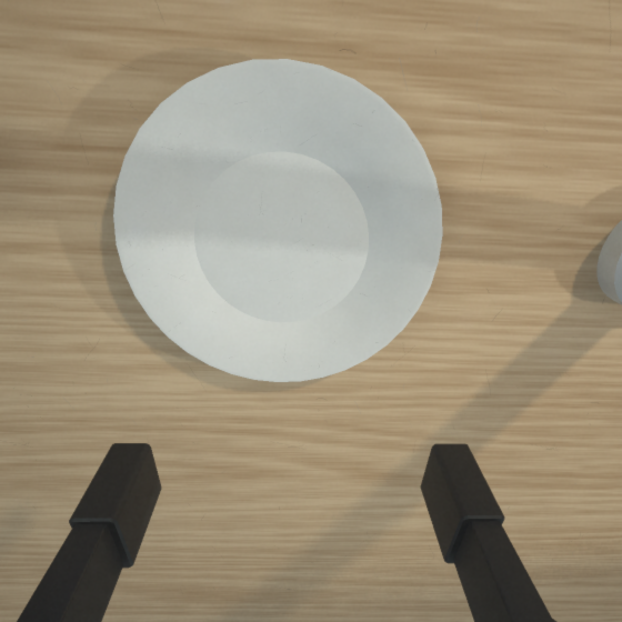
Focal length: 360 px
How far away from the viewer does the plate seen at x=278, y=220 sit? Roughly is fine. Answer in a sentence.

Measured from the camera, the plate seen at x=278, y=220 is 24 cm away.

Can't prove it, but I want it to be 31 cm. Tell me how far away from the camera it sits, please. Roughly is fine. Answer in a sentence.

The plate seen at x=278, y=220 is at a depth of 24 cm.

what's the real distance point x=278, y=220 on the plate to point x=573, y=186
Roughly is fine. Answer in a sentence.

A straight line from point x=278, y=220 on the plate to point x=573, y=186 would be 20 cm long.

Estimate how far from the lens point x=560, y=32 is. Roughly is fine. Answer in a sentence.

Along the camera's viewing axis, point x=560, y=32 is 20 cm out.

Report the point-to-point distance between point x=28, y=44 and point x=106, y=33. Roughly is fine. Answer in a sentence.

Between point x=28, y=44 and point x=106, y=33, the distance is 4 cm.

